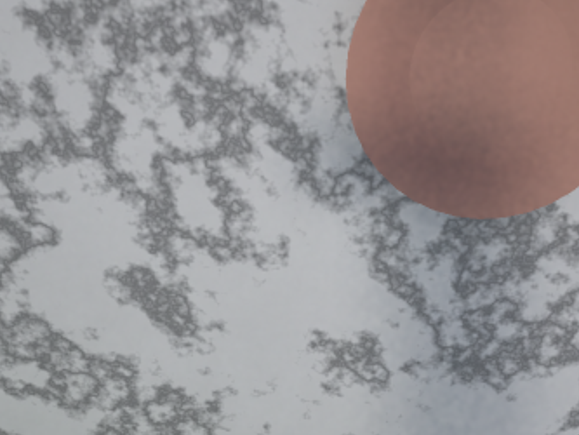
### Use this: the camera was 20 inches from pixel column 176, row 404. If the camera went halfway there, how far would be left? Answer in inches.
10 inches

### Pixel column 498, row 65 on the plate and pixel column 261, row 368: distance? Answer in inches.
Approximately 11.5 inches

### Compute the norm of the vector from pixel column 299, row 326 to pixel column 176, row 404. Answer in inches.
Approximately 5.3 inches

